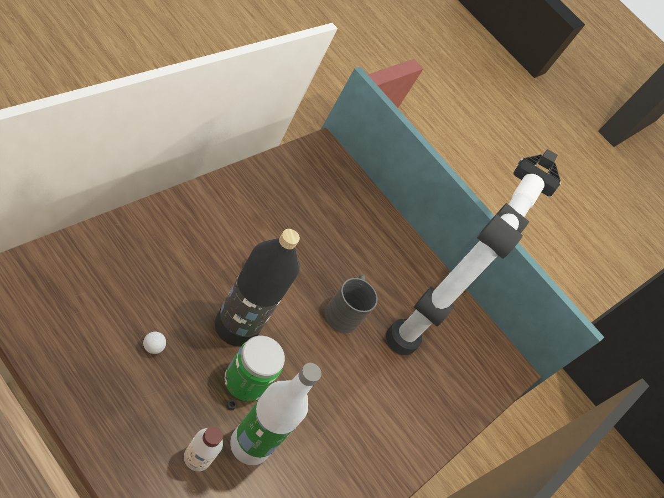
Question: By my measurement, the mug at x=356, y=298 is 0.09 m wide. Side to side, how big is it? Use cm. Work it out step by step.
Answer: Physical size: about 9.0 cm (from the question)
There's nothing to calculate: the width is 9.0 cm.
